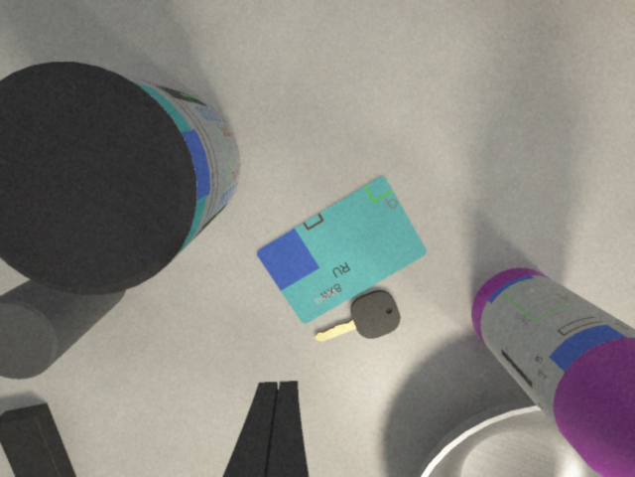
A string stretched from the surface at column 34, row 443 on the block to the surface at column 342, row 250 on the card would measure 0.219 m.
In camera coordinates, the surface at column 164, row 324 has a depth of 0.266 m.
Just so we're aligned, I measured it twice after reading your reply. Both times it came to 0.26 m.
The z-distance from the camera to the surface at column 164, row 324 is 0.26 m.
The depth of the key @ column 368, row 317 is 0.259 m.
